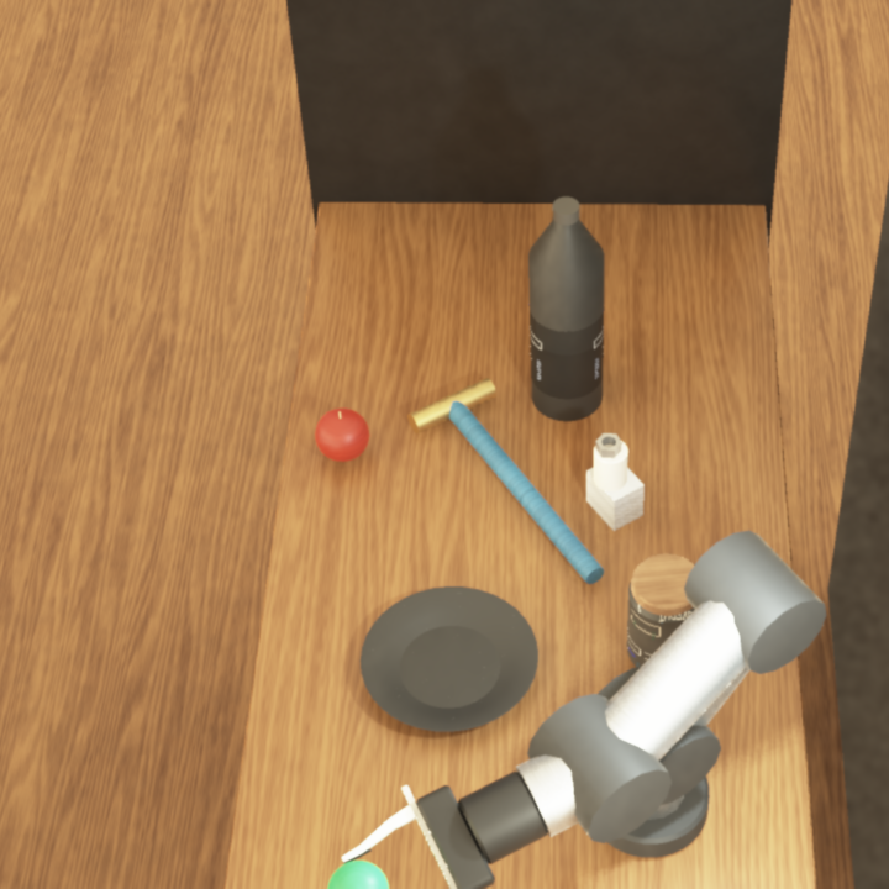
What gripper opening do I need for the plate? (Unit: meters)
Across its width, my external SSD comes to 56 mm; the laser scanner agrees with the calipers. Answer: About 0.19 metres
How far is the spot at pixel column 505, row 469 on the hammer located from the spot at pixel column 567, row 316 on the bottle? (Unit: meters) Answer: About 0.2 metres
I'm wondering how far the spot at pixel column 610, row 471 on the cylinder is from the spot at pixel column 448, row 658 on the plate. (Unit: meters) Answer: About 0.28 metres
